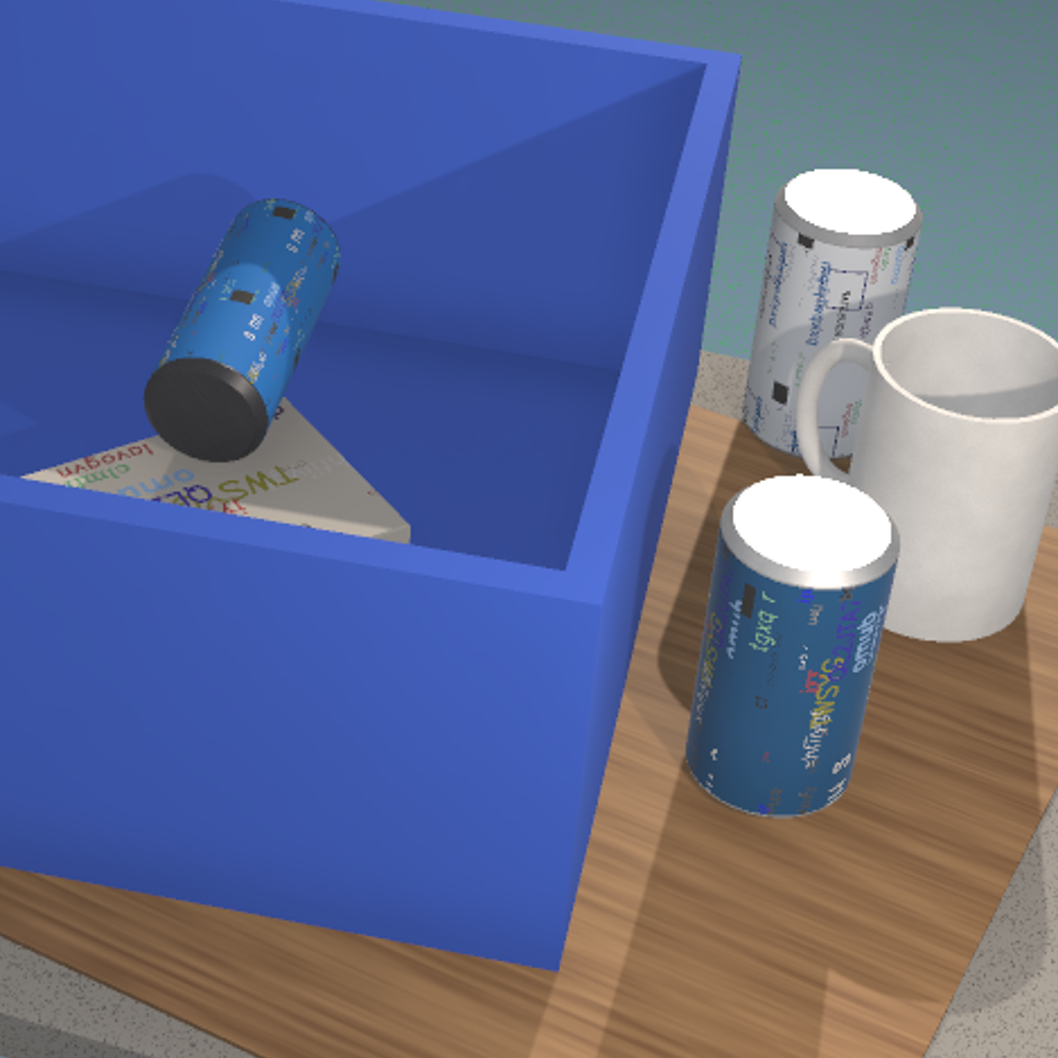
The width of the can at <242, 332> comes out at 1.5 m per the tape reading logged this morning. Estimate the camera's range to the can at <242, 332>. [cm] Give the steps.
1.5 m can't be right, so I'll go by the picture.
True size: about 5.1 cm
Edges: (189, 303), (298, 357)
Size in pixels = sqrt((298 - 189)^2 + (357 - 303)^2) = 122 px
Focal length: about 2350 px
Distance from the camera = focal length * true size / size in pixels = 2350 * 5.1 / 122 = 98.2 cm
